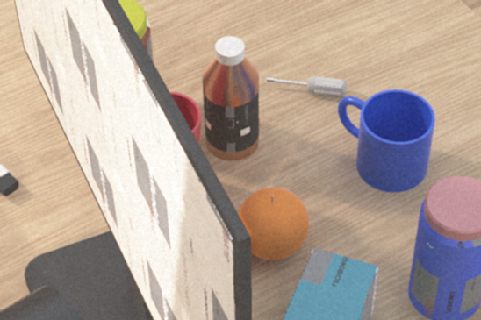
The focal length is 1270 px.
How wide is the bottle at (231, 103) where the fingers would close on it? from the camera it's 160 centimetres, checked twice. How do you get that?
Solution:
Depth = 160.0 cm, as given
Edges: (204, 98), (258, 98)
Apparent size = 258 - 204 = 54 px
Real size = depth * apparent size / focal length = 160.0 * 54 / 1270 = 6.8 cm
